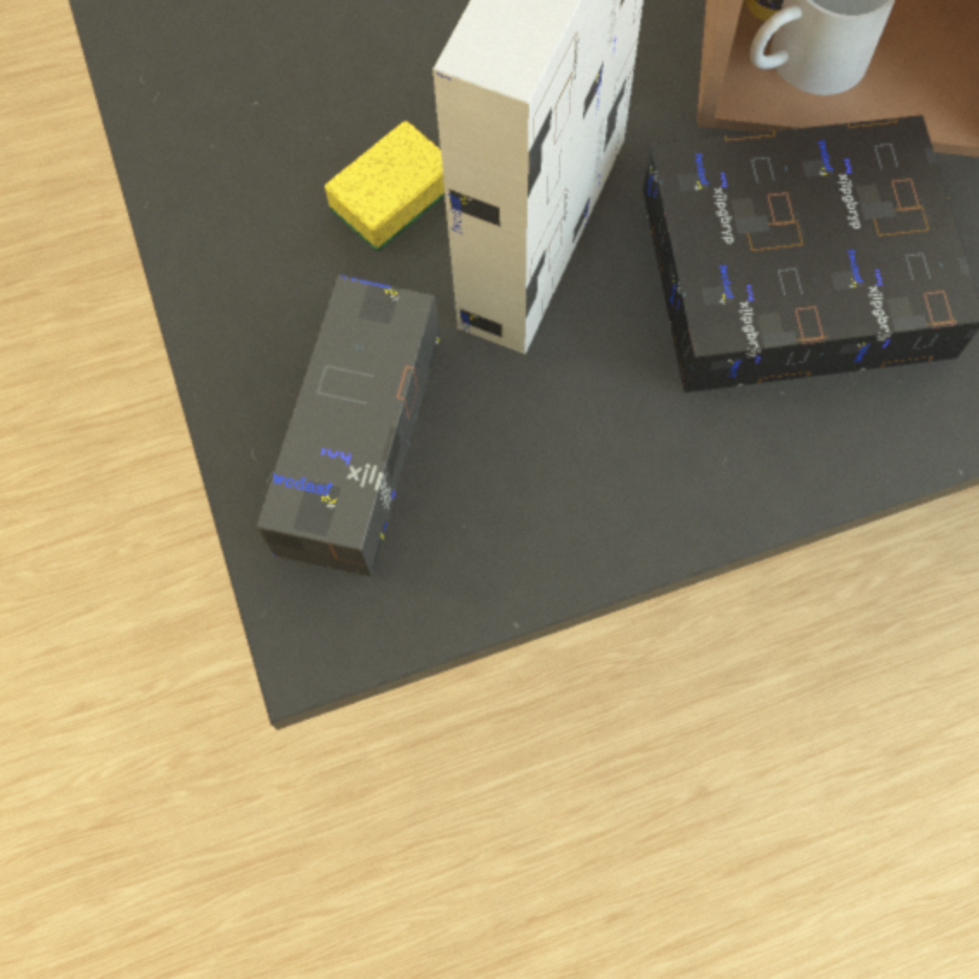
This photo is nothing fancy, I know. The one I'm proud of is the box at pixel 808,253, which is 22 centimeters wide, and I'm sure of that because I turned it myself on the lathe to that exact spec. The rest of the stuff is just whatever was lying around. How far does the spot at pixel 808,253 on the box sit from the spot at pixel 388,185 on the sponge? 32 centimeters
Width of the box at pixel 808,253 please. 22 centimeters
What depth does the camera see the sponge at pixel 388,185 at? 94.4 centimeters
